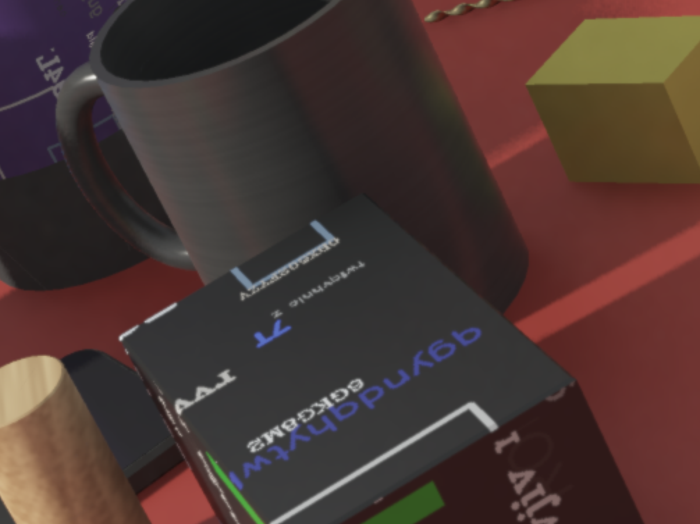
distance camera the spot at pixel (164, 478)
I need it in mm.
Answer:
776
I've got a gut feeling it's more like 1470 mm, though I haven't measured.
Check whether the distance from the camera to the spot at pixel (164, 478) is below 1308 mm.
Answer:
yes
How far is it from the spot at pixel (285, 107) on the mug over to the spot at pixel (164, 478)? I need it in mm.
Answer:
108
